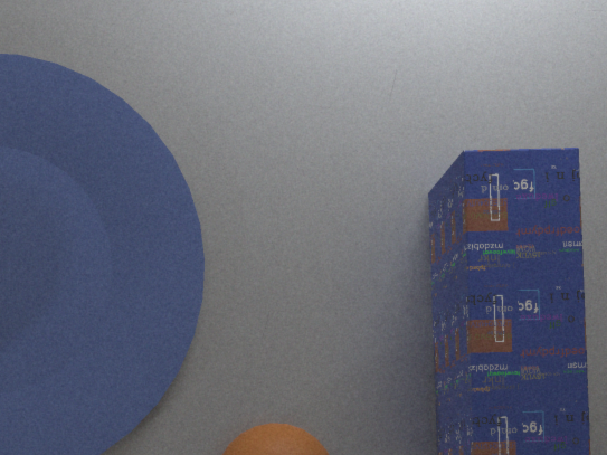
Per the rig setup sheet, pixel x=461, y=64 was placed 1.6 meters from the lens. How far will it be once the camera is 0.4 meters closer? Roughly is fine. 1.2 meters
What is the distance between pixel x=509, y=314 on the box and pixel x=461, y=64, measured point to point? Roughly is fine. 0.2 meters
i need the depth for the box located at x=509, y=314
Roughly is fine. 1.4 meters
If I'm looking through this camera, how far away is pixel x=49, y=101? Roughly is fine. 1.6 meters
